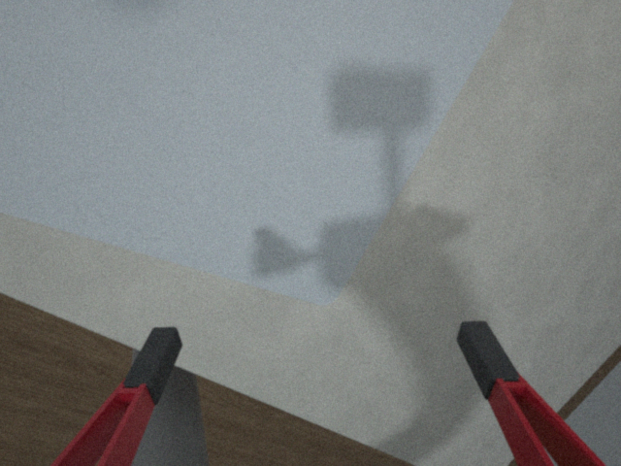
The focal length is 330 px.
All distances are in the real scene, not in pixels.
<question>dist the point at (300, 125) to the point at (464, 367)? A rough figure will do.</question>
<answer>about 40 centimeters</answer>
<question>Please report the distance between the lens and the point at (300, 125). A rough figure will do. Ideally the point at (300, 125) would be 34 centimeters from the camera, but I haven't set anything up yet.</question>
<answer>about 23 centimeters</answer>
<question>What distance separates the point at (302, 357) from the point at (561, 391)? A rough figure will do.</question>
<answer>about 62 centimeters</answer>
